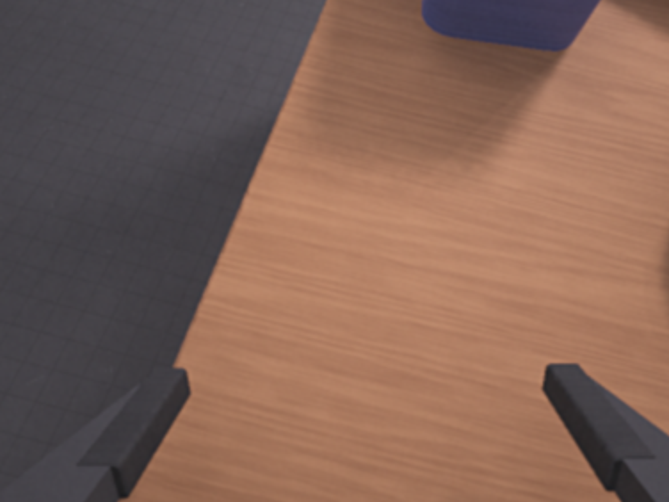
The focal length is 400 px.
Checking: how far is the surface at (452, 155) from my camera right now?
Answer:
183 mm
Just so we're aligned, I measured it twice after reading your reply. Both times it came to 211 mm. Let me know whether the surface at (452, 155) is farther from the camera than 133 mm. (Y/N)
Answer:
Y
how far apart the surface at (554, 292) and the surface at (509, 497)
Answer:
90 mm
